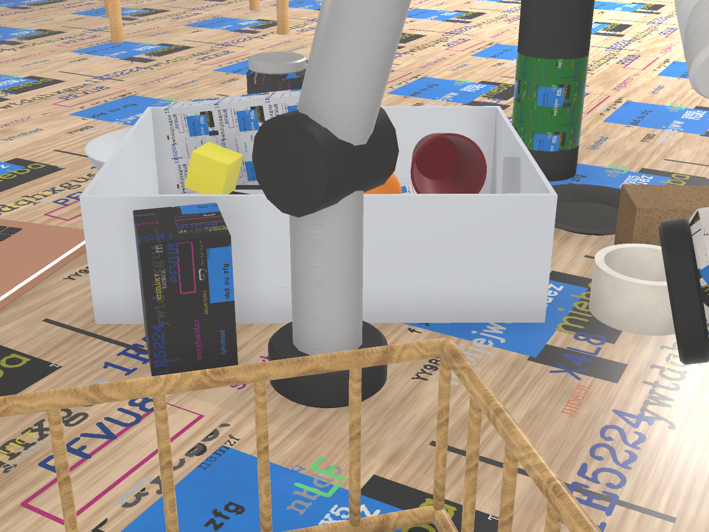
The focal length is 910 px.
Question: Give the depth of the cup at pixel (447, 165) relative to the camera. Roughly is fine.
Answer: 39 in

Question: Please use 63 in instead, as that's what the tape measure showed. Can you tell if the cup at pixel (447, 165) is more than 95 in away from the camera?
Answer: no

